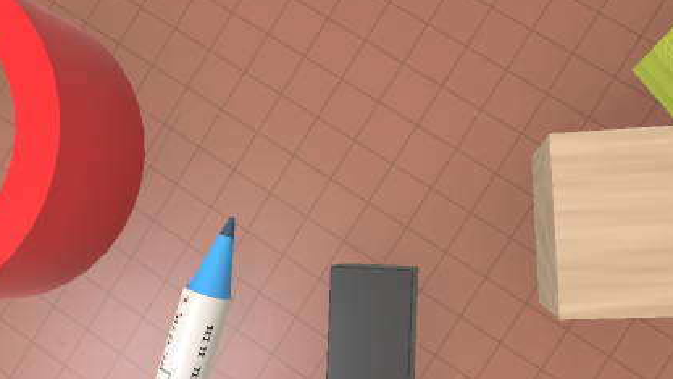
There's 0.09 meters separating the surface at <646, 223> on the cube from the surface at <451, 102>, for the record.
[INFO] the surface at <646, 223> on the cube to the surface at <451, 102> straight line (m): 0.09
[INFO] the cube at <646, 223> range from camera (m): 0.18
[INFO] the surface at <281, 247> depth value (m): 0.26
